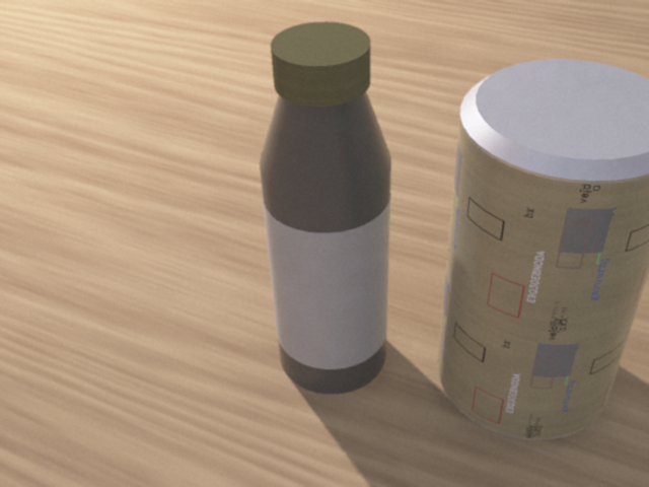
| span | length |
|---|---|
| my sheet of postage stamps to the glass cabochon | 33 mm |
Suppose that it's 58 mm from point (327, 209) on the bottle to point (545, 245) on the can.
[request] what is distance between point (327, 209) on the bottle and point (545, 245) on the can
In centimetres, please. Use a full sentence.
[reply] A string stretched from point (327, 209) on the bottle to point (545, 245) on the can would measure 5.8 cm.
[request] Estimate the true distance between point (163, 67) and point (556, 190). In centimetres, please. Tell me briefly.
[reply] The 3D distance between point (163, 67) and point (556, 190) comes to 32 cm.
